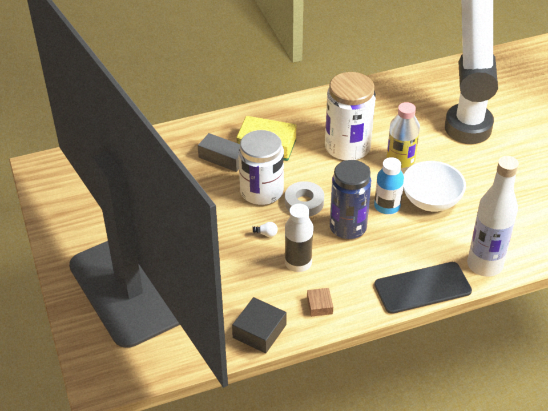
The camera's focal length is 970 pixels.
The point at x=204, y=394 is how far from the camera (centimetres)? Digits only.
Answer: 227
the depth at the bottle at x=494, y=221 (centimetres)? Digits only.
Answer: 152
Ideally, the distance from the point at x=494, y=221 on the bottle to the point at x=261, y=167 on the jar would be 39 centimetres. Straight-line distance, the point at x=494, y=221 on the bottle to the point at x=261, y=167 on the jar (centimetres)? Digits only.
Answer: 40
